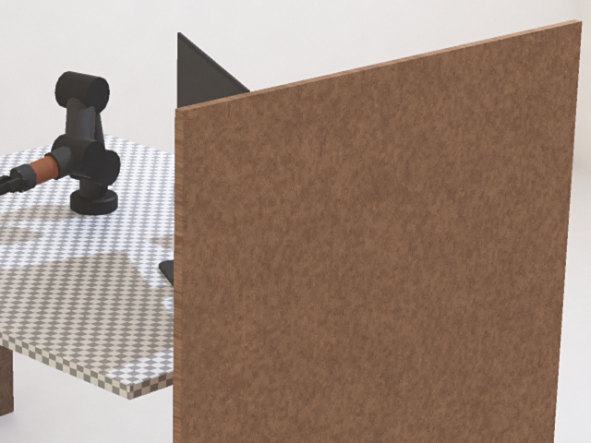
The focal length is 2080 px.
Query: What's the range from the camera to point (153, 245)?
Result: 4.47m
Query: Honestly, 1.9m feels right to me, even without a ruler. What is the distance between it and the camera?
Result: 4.47m
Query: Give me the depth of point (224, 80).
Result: 4.03m
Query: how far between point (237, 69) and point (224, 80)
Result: 3.41m
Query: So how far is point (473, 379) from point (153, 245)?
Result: 0.76m
